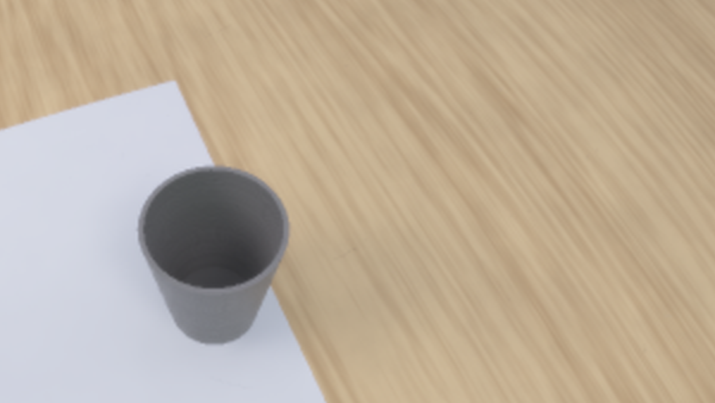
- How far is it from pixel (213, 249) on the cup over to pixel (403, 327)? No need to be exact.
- Around 5 inches.
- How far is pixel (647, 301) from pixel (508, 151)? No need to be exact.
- Around 6 inches.
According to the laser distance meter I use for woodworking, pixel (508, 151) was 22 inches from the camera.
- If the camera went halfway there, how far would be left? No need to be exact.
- 11 inches.
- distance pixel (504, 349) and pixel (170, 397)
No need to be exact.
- Around 9 inches.
